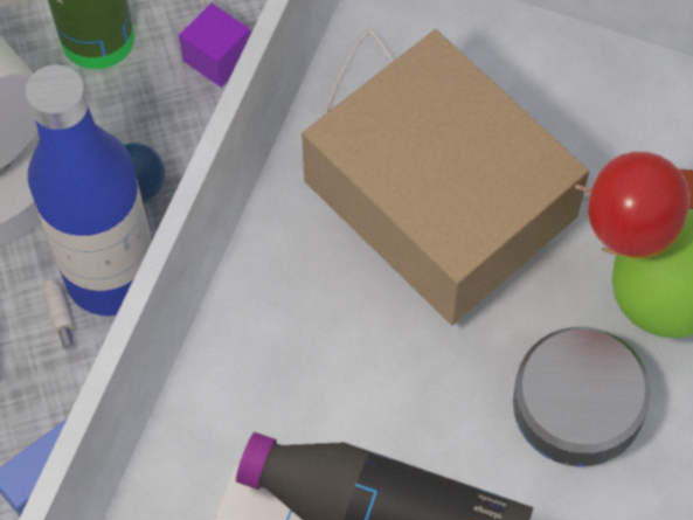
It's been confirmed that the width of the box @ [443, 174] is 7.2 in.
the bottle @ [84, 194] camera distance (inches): 47.8
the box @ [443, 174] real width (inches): 7.2
